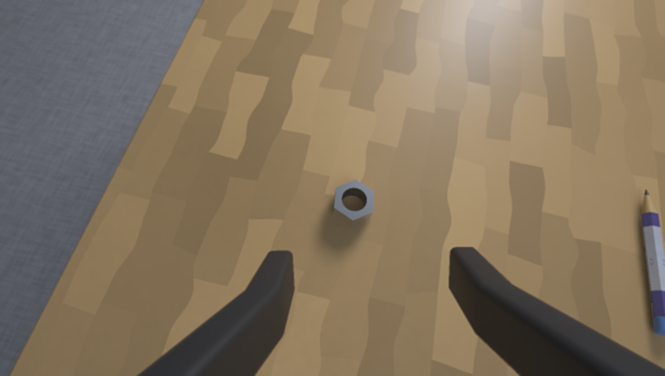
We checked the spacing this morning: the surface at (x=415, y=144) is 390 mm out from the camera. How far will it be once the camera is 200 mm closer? 190 mm
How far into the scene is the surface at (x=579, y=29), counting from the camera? 472 mm
